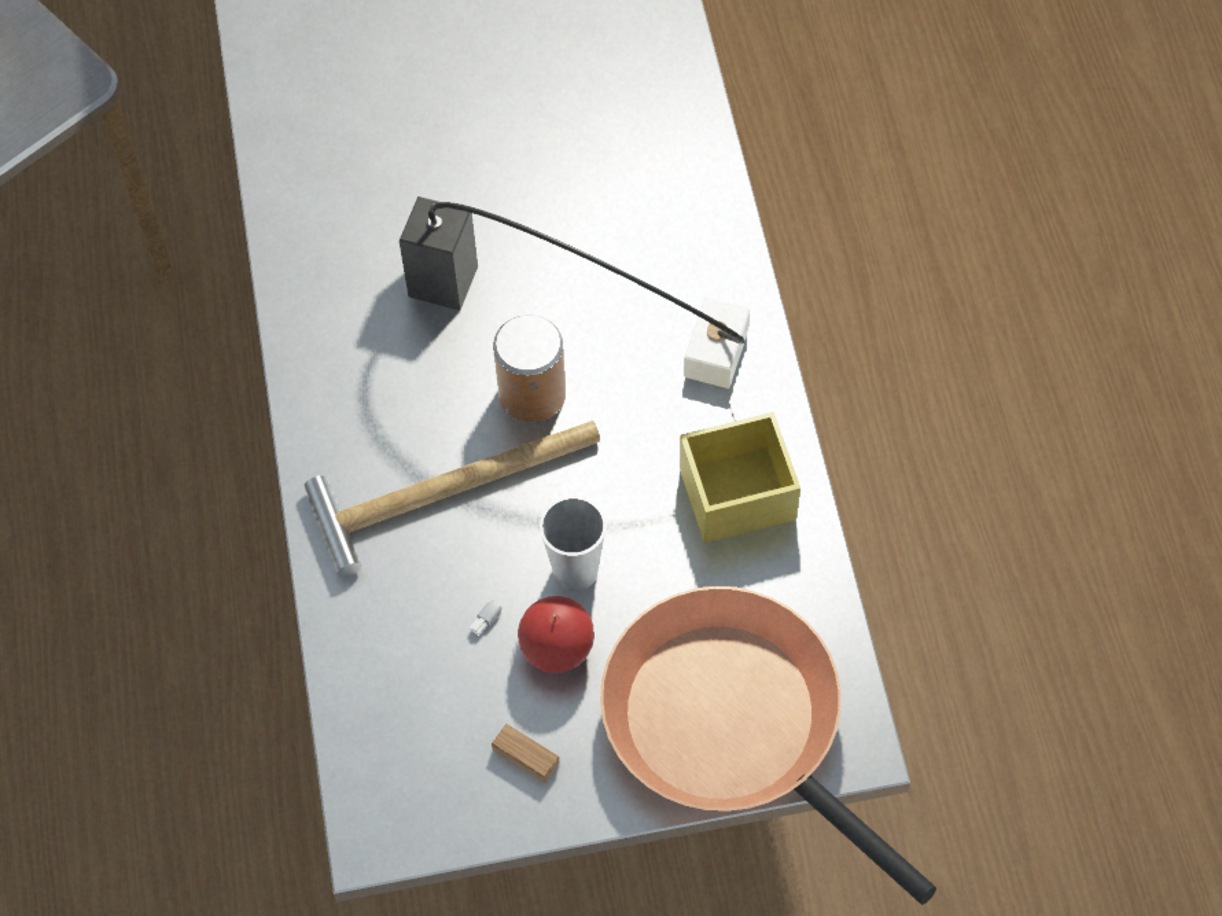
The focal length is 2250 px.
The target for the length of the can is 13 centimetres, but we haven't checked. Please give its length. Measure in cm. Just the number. 12
